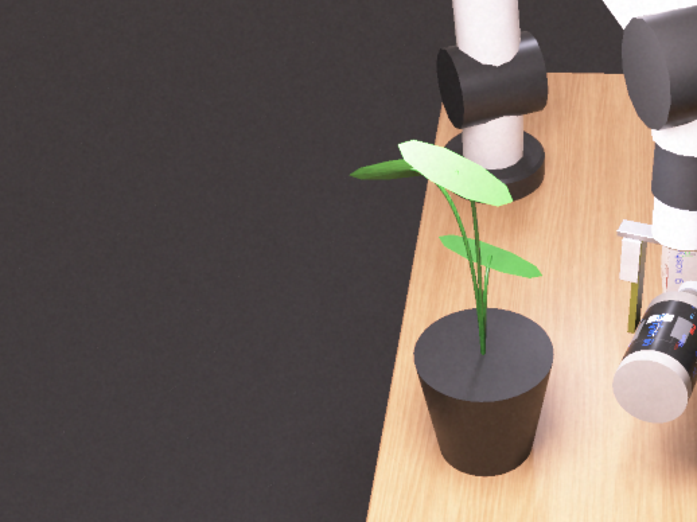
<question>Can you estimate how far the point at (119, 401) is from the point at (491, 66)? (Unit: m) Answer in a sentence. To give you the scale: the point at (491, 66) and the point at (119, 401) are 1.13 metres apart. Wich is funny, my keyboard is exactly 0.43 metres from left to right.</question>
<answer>It's 1.13 metres.</answer>
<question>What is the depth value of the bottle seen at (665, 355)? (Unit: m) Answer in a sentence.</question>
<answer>The camera is 1.37 metres from the bottle seen at (665, 355).</answer>
